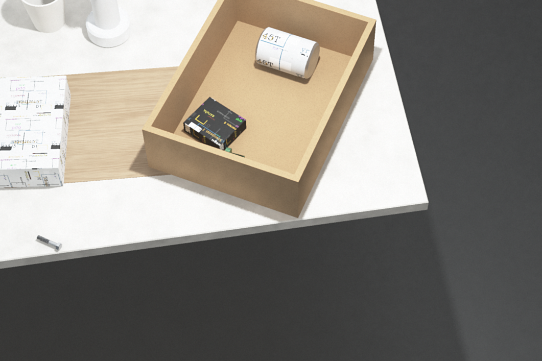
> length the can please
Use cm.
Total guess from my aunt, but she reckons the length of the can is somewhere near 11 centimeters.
12 centimeters.
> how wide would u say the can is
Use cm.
7 centimeters.
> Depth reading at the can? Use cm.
232 centimeters.
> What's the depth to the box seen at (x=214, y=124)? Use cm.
227 centimeters.
